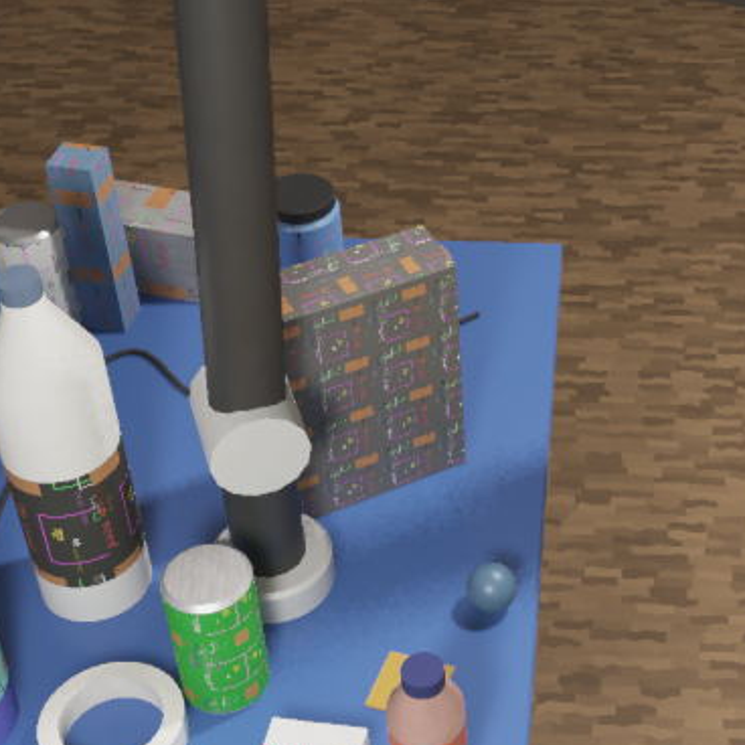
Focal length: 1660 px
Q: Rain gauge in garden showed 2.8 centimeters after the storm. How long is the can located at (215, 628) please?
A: 13.2 centimeters
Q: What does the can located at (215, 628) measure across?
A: 6.2 centimeters
